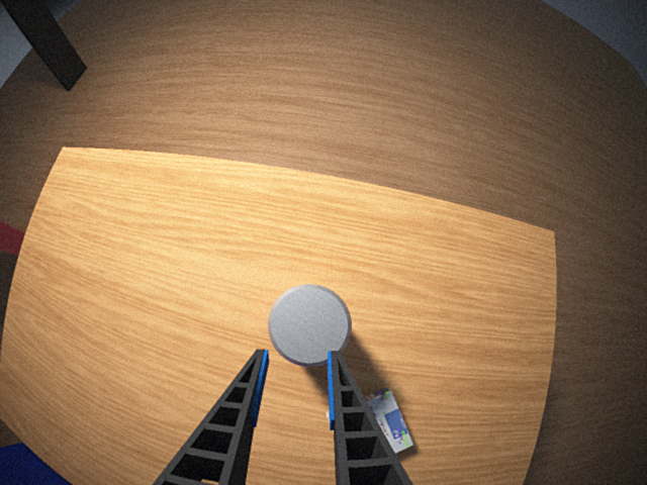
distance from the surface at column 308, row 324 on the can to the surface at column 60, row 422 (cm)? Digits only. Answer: 49.4
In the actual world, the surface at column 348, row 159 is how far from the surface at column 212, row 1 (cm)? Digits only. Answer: 198.2
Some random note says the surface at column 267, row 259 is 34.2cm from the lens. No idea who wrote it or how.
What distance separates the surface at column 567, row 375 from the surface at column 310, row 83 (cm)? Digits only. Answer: 193.8
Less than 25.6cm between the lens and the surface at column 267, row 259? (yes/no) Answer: No.
